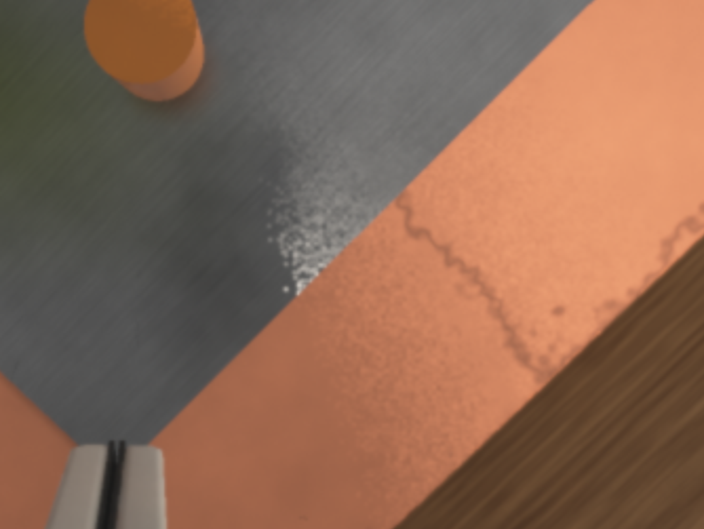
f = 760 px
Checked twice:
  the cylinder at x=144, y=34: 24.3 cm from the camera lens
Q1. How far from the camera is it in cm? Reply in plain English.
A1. 24.3 cm from the camera.

